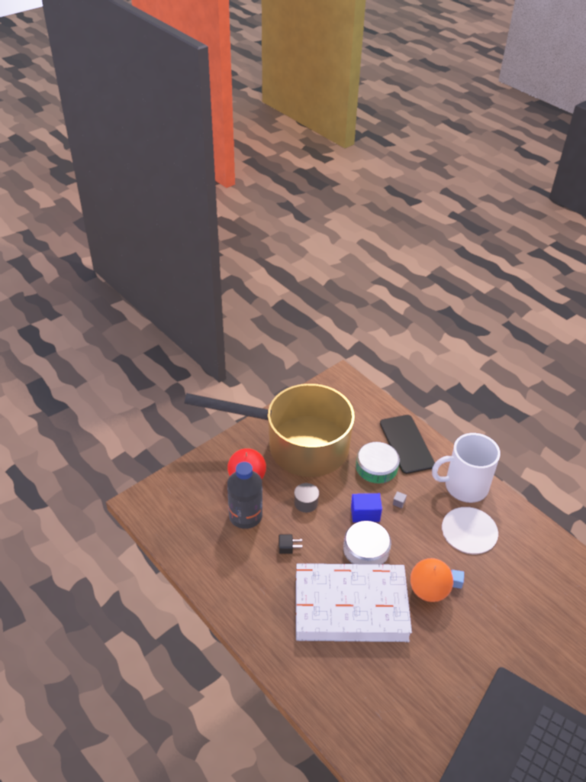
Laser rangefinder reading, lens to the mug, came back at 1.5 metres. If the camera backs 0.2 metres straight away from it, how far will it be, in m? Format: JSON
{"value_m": 1.7}
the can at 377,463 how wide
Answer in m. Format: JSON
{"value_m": 0.08}
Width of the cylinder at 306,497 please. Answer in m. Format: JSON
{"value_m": 0.04}
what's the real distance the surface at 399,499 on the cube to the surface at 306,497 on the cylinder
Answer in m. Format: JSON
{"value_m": 0.18}
